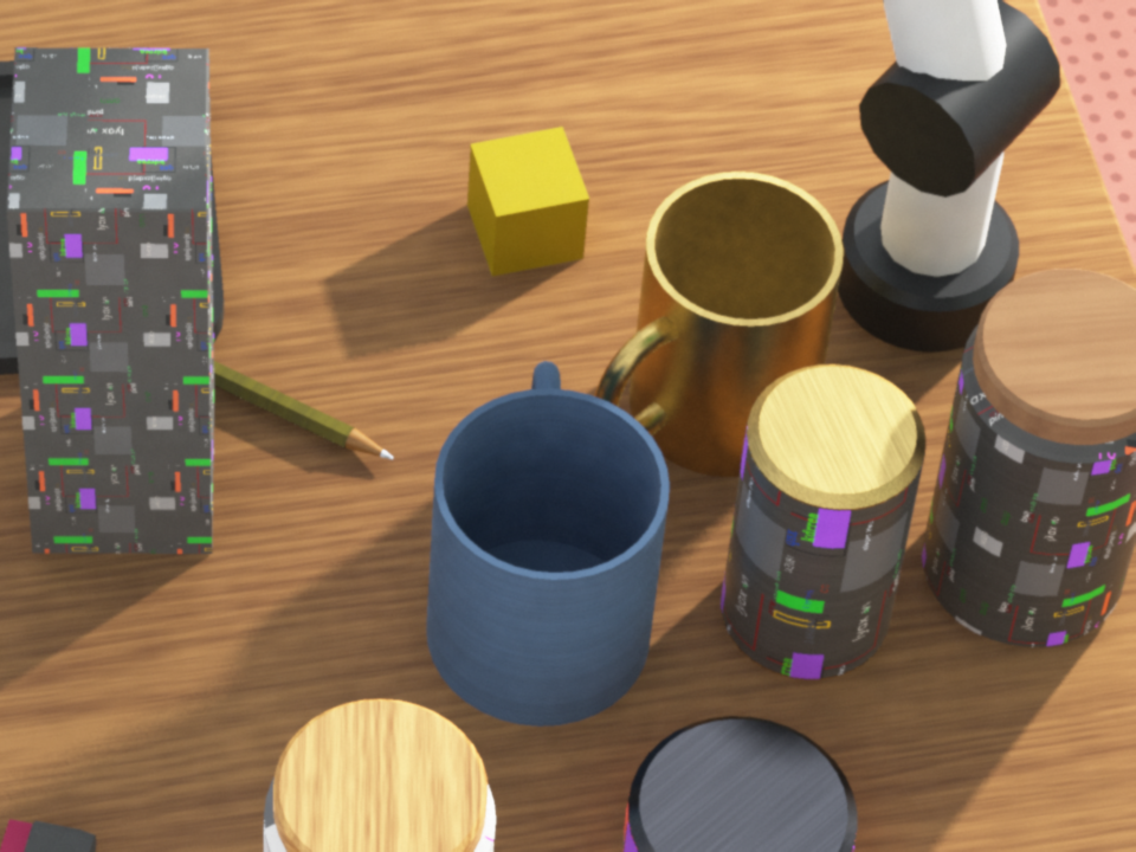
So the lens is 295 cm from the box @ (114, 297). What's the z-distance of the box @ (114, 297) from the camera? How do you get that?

Distance = 295.0 cm (your figure)
There's nothing to calculate: the depth is 295.0 cm.
